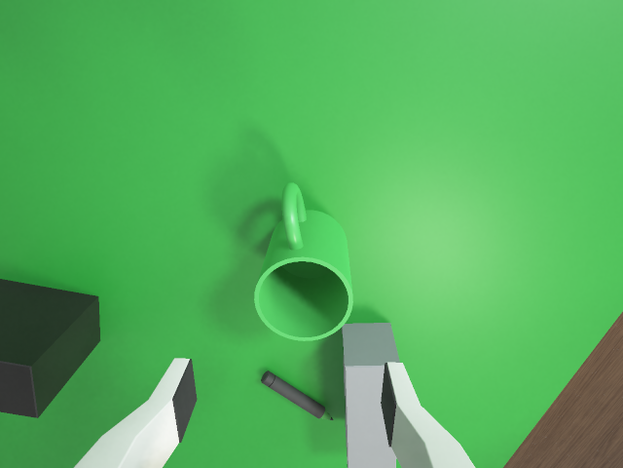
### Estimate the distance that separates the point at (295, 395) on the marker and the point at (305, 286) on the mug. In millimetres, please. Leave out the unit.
133

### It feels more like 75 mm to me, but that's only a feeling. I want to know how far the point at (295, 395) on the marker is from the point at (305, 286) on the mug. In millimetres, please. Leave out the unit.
133

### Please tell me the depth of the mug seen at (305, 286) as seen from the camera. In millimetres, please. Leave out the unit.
337

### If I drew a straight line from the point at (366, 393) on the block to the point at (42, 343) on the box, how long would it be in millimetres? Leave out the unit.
262

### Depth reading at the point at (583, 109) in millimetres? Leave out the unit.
288

